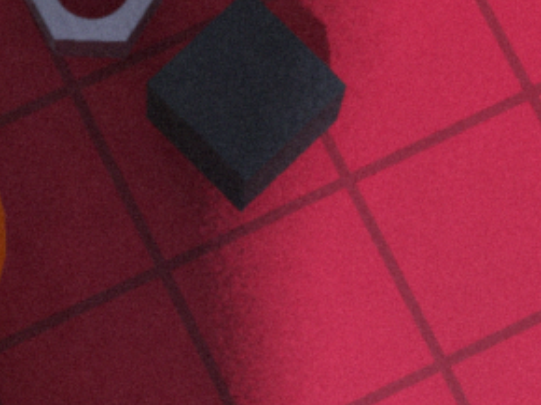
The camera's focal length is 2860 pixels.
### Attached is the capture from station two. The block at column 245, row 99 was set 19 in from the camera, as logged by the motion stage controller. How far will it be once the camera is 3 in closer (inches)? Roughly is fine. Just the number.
16

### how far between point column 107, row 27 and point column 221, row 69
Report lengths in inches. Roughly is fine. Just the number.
1

